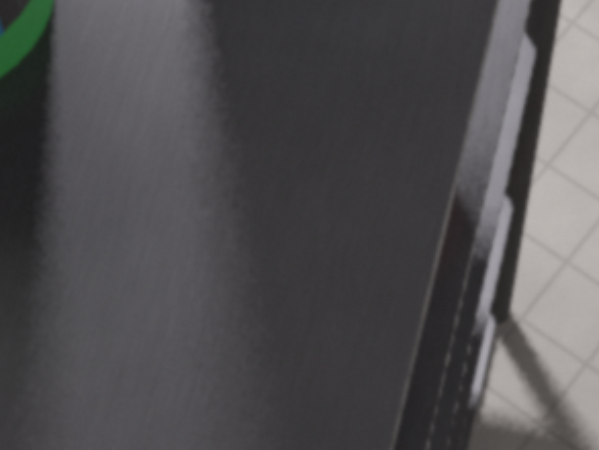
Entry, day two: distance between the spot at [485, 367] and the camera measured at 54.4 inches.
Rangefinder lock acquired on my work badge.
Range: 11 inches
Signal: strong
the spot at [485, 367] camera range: 54.4 inches
